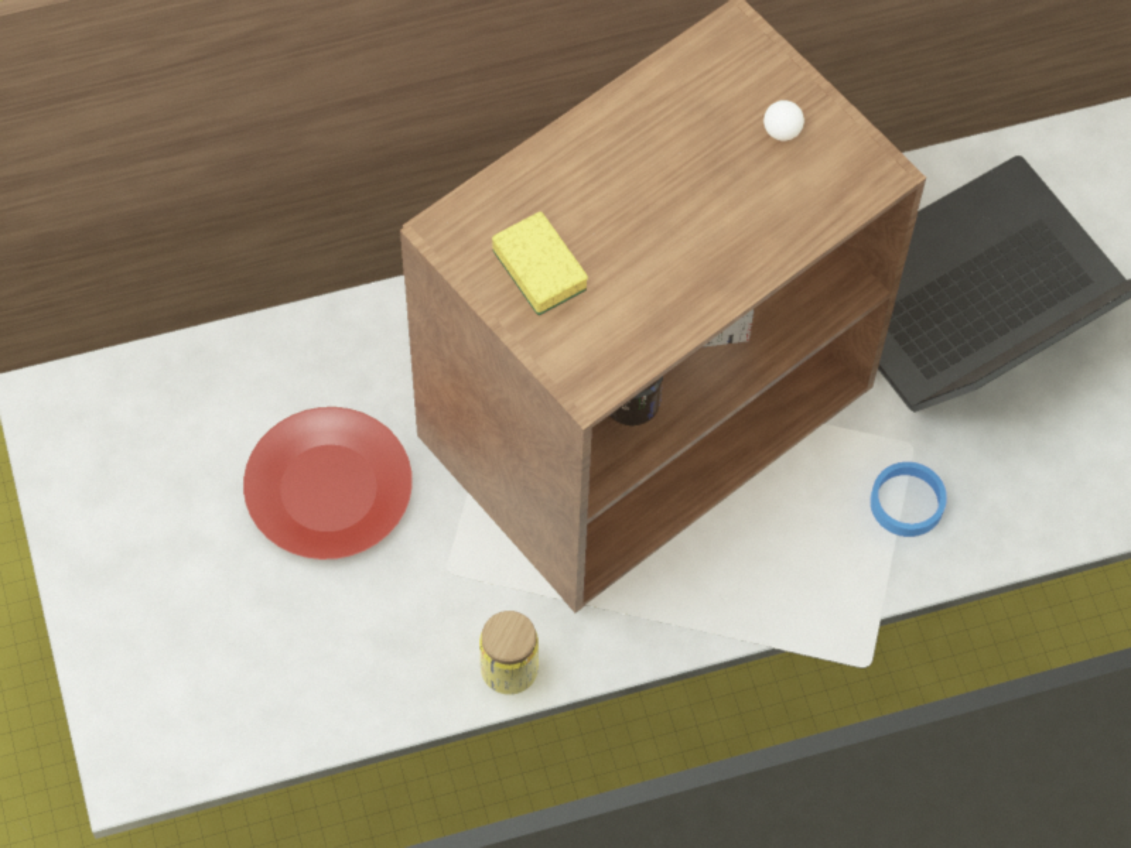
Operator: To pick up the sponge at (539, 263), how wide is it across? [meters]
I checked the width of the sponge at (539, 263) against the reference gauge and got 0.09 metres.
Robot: 0.09
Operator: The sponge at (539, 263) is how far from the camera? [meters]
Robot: 3.81
